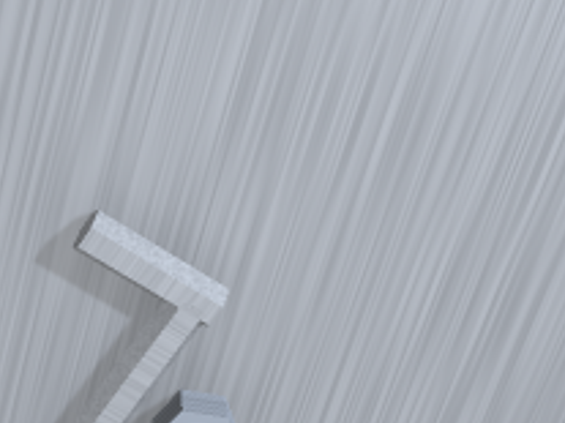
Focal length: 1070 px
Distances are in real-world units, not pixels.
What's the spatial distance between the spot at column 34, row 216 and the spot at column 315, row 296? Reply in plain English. approx 58 mm
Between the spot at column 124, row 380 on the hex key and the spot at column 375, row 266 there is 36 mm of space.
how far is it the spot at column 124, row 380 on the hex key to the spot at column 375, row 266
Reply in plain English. No need to estimate: it's 36 mm.
